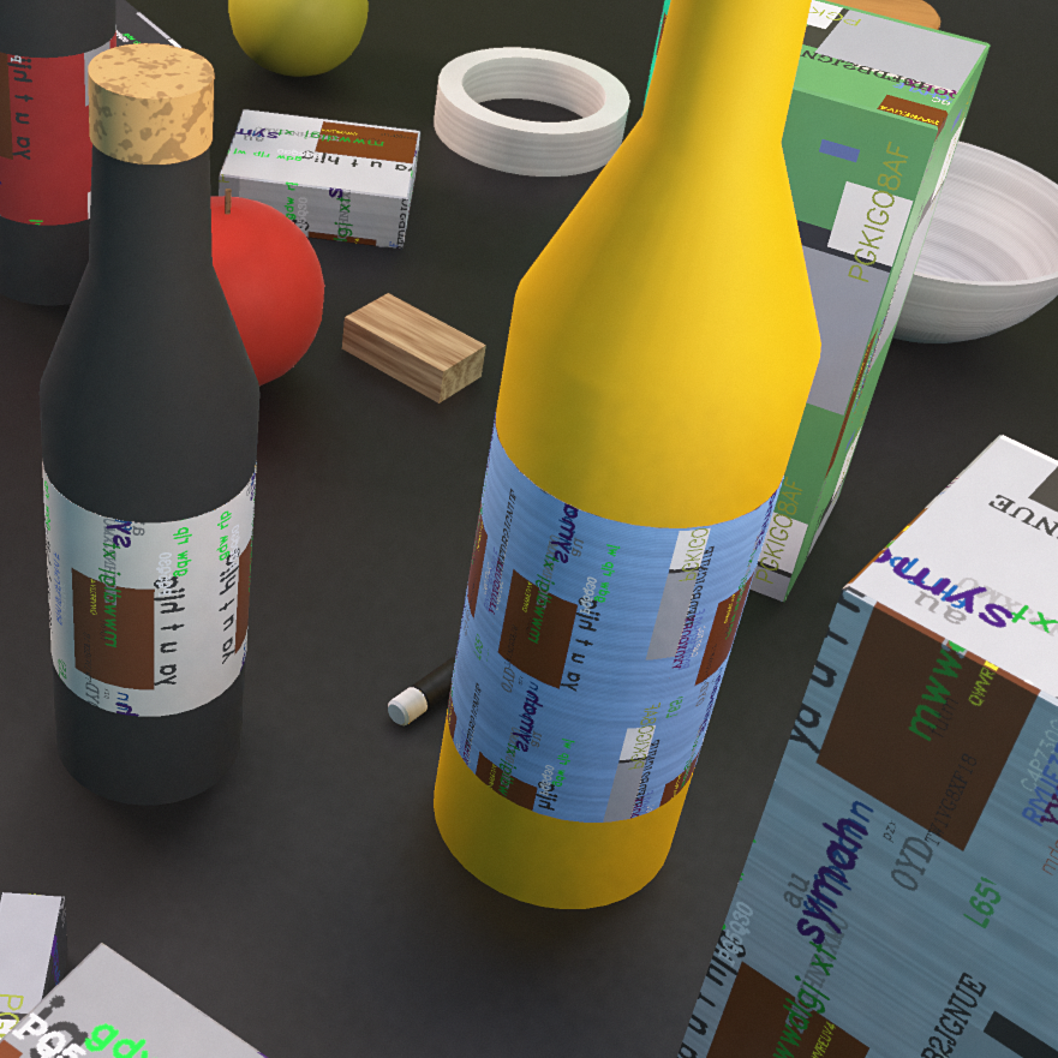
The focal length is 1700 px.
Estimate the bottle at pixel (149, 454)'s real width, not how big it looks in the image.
around 5.8 cm
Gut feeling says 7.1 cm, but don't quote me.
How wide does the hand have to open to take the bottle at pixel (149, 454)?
around 5.8 cm
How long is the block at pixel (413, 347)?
around 6 cm
